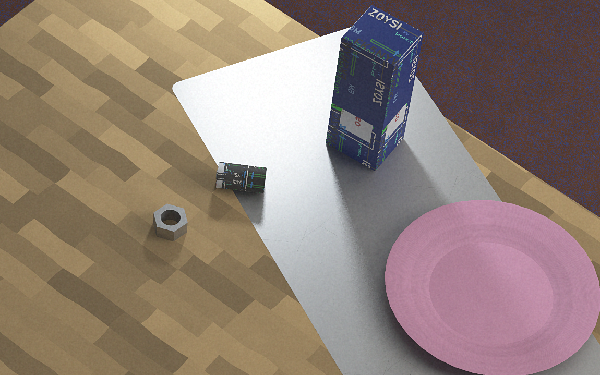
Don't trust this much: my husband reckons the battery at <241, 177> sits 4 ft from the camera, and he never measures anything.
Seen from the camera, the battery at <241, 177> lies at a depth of 9.1 ft.
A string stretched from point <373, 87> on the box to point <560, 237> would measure 1 ft.
